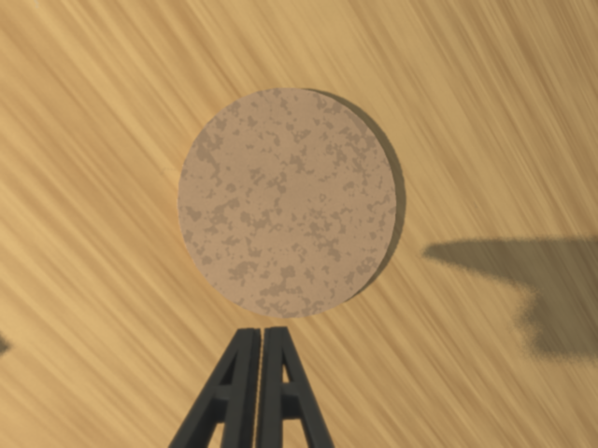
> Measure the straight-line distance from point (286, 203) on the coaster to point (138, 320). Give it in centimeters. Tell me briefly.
I get 6.6 centimetres.
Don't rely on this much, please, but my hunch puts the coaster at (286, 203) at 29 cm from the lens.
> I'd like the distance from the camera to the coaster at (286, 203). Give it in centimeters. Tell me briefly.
I'd say 14.3 centimetres.
